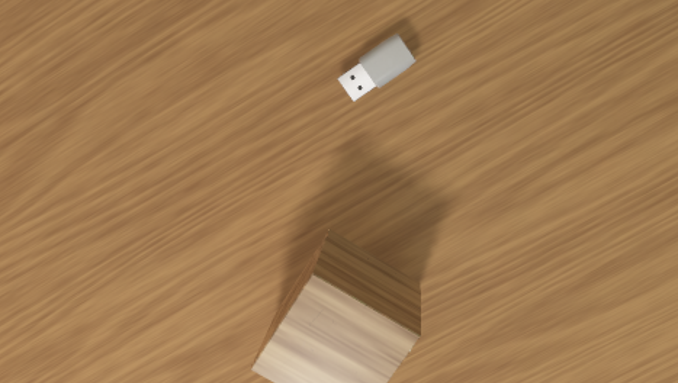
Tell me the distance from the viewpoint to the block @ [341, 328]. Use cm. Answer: 25.1
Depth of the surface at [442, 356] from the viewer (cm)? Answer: 30.4
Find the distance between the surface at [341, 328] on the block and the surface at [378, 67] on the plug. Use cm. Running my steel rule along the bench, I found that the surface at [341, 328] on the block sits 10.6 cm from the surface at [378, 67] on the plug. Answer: 10.6
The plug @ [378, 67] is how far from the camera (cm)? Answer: 26
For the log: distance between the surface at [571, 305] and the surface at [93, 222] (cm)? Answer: 22.4
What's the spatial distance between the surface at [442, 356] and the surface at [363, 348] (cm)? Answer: 6.8
